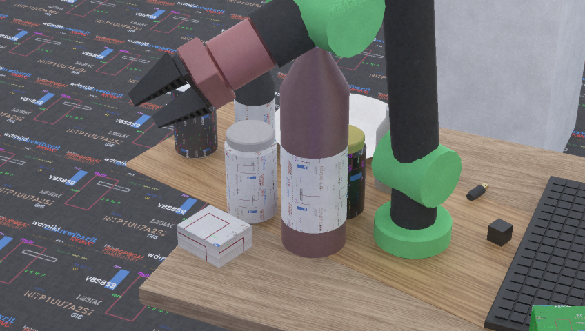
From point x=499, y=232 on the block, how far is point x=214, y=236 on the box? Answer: 1.2 feet
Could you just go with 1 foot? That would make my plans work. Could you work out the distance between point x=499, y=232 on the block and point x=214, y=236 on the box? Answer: 1.2 feet
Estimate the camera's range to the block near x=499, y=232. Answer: 5 feet
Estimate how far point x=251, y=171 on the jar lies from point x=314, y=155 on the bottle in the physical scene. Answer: 0.4 feet
